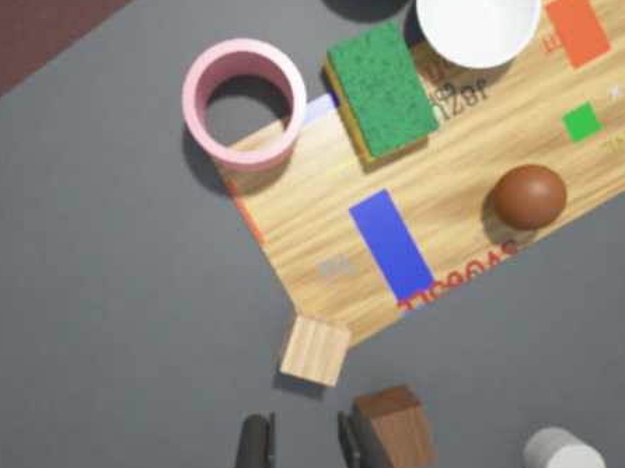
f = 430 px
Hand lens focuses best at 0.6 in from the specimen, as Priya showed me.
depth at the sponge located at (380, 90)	14.1 in
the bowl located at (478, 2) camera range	15.3 in
